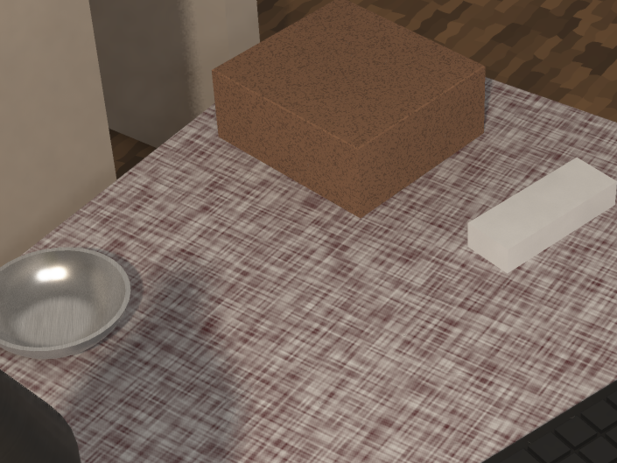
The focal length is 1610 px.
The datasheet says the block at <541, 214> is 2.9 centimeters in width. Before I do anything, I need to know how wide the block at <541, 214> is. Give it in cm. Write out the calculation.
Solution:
Physical span = 2.9 cm (from the question)
There's nothing to calculate: the width is 2.9 cm.
